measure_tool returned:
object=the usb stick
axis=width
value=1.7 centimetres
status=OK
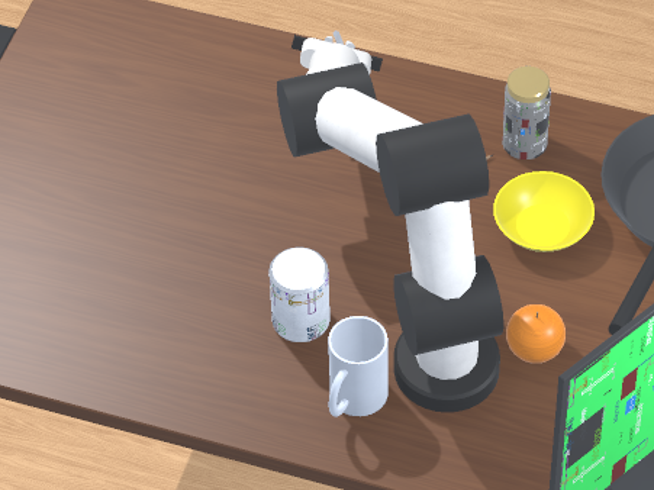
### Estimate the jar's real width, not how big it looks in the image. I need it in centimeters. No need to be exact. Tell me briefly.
Just about 6 centimetres.

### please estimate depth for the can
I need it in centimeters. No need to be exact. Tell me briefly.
Close to 319 centimetres.

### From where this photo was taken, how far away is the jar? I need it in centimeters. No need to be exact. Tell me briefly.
Around 338 centimetres.

